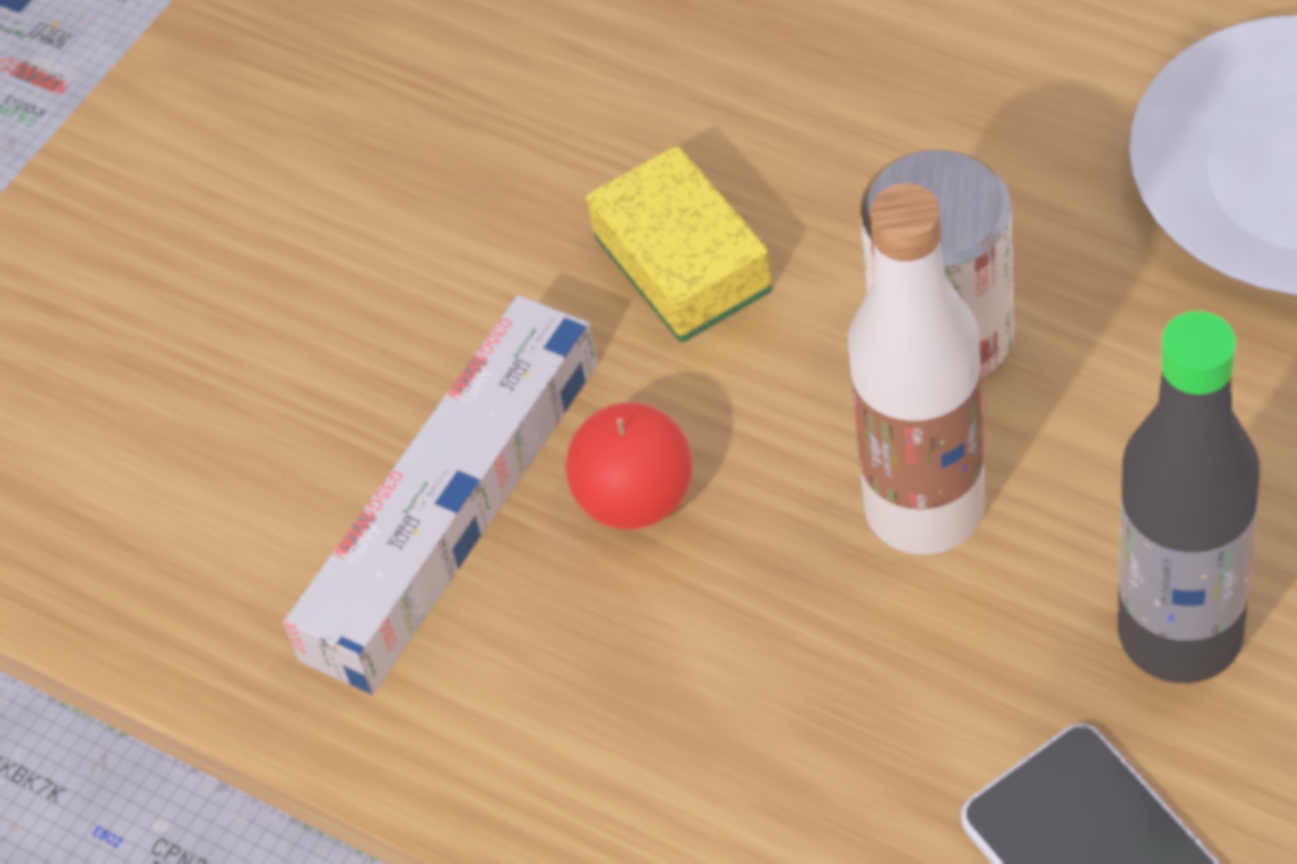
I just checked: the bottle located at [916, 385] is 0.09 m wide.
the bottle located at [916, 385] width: 0.09 m
